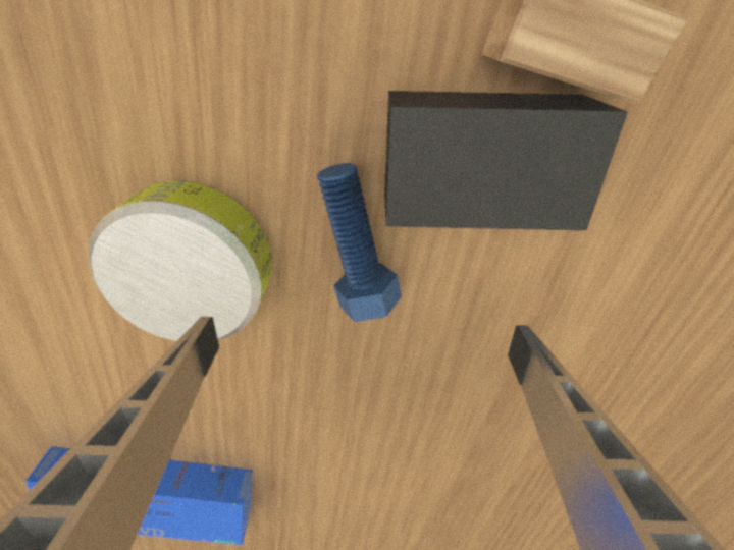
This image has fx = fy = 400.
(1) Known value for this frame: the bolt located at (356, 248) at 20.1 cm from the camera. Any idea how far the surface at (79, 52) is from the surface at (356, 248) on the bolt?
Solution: Around 14.9 cm
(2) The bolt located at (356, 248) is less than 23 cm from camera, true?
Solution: Yes
